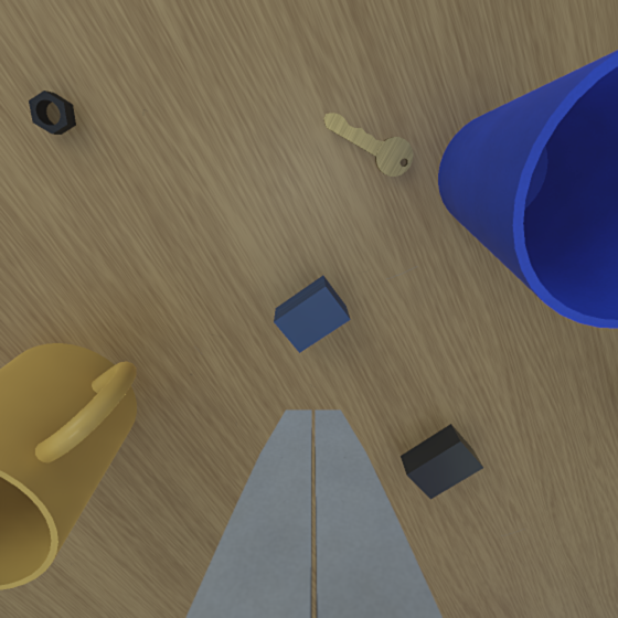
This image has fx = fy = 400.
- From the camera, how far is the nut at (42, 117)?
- 191 millimetres
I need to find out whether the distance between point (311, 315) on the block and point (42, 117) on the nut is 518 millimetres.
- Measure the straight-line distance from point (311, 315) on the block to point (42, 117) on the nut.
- 162 millimetres
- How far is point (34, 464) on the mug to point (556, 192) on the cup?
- 274 millimetres
